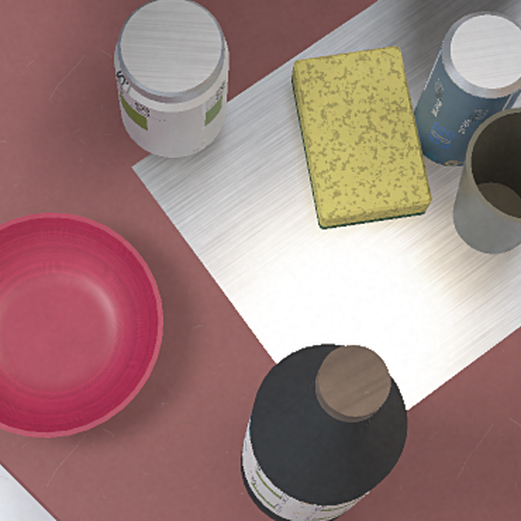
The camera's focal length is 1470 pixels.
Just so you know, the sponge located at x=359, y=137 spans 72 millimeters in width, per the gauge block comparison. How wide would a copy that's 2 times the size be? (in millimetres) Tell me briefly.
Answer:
That comes to 144 millimeters.
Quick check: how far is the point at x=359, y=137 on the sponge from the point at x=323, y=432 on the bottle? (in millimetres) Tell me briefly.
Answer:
I get 307 millimeters.
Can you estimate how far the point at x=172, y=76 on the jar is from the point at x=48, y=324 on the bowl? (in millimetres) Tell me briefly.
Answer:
It comes to 182 millimeters.
